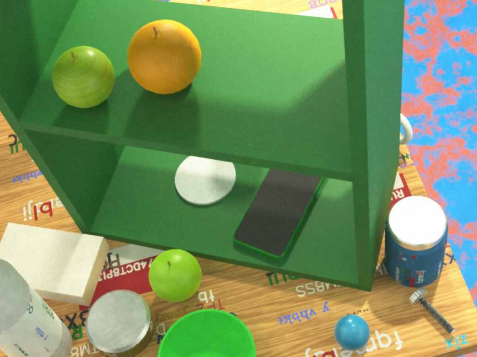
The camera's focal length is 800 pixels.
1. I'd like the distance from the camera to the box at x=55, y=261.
42.3 in
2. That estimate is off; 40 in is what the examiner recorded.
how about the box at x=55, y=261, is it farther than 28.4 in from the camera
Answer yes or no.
yes
